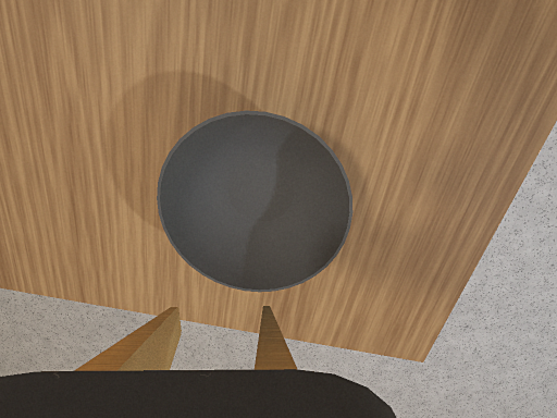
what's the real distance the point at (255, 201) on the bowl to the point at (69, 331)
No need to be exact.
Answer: 164 cm
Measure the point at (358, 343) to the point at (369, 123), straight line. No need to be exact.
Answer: 31 cm
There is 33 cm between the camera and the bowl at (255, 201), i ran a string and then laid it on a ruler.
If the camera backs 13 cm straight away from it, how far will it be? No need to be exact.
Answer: 46 cm
